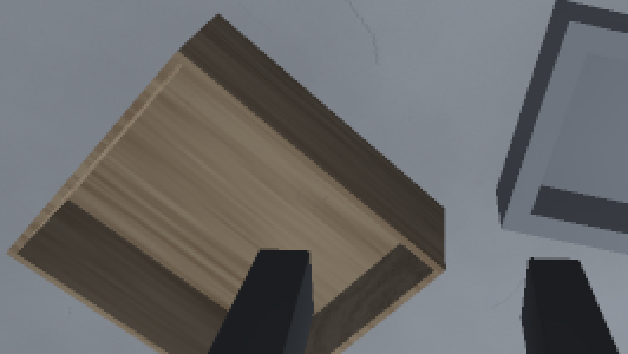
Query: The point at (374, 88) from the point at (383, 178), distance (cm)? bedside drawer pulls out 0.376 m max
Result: Roughly 2.7 centimeters.
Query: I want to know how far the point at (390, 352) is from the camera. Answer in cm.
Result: Roughly 25 centimeters.
